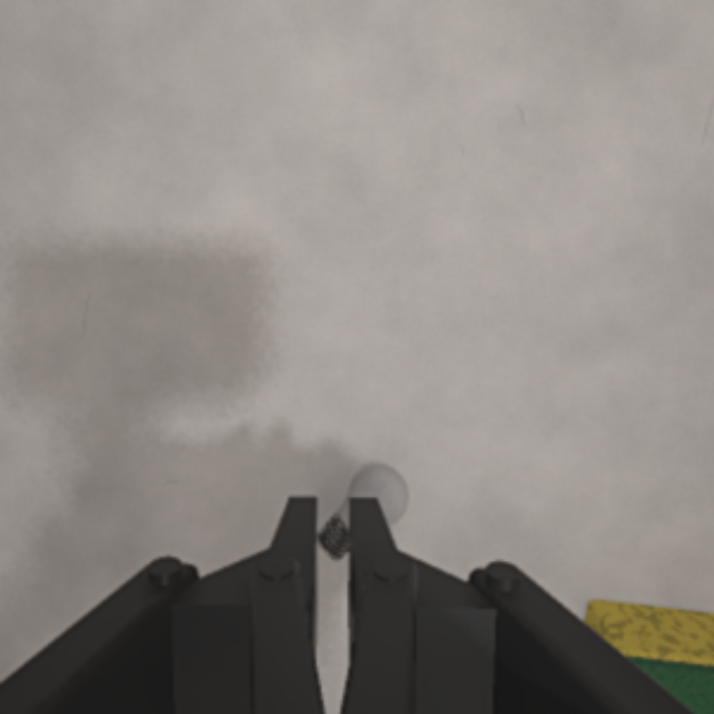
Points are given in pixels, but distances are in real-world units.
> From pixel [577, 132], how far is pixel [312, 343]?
My estimate is 130 millimeters.
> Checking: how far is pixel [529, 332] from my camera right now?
Somewhere near 276 millimeters.
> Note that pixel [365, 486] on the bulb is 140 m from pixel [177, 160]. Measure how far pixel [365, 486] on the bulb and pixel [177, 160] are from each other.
140 m can't be right. It looks like about 142 millimeters.
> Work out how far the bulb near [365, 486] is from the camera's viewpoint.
Close to 269 millimeters.
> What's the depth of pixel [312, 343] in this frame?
The camera is 272 millimeters from pixel [312, 343].
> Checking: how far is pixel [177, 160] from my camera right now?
I'd estimate 249 millimeters.
